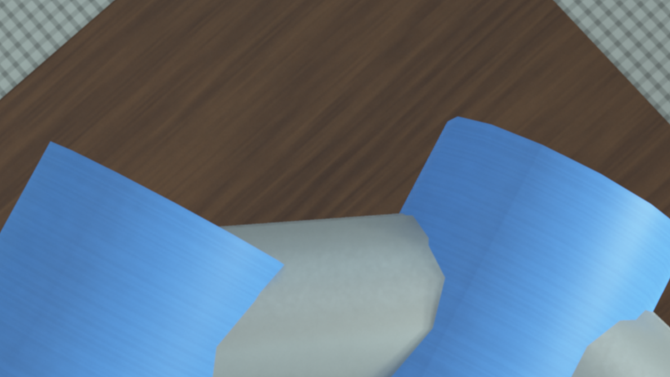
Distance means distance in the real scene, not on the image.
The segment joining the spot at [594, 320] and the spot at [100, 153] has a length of 49.9 cm.
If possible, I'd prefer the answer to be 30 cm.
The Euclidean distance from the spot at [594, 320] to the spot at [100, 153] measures 49.9 cm.
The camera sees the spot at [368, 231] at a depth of 64 cm.
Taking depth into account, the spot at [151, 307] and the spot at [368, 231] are 9.2 cm apart.
